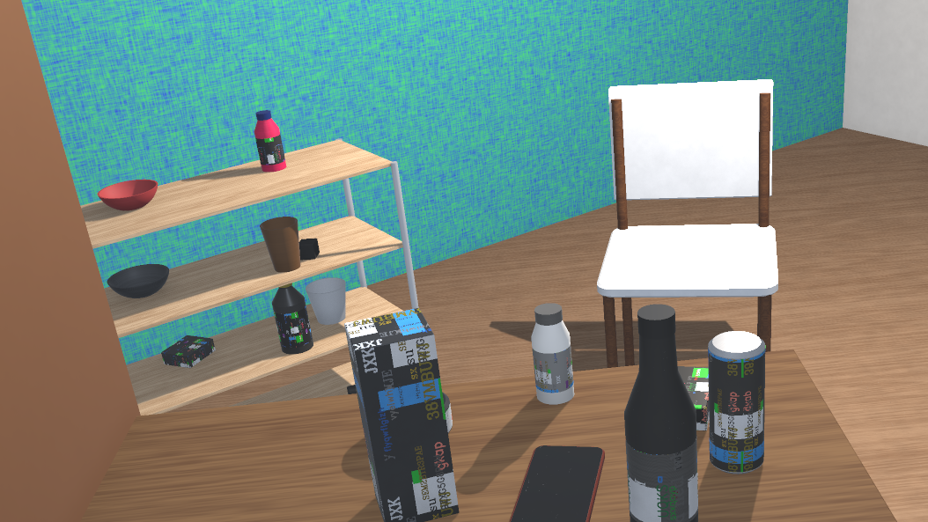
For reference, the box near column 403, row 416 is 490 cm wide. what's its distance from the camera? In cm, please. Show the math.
490 cm can't be right, so I'll go by the picture.
Real size ~ 7.5 cm
Edge pixels: (362, 426), (444, 411)
Apparent size = sqrt((444 - 362)**2 + (426 - 411)**2) = 83 px
Focal length ~ 1090 px
Distance = focal length * real size / apparent size = 1090 * 7.5 / 83 = 98.5 cm
